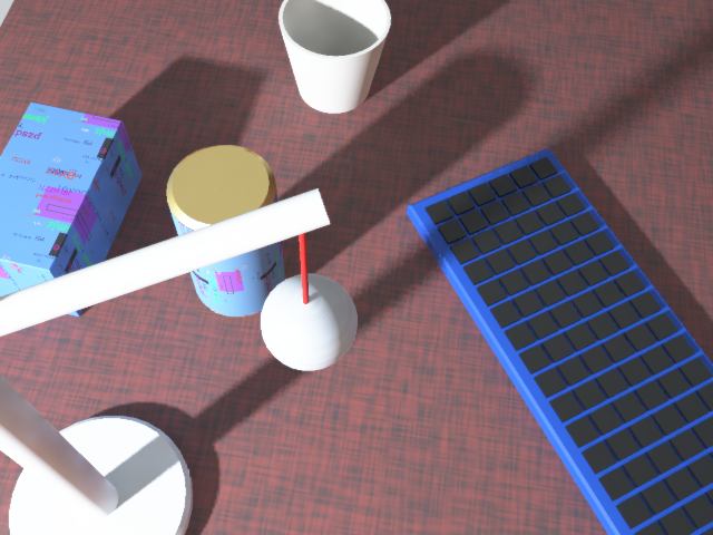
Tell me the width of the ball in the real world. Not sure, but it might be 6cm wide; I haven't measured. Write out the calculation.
Depth ≈ 33.5 cm
Edges: (261, 322), (357, 322)
Apparent span = 357 − 261 = 96 px
Focal length ≈ 780 px
Physical span = depth × apparent span / focal length = 33.5 × 96 / 780 = 4.1 cm
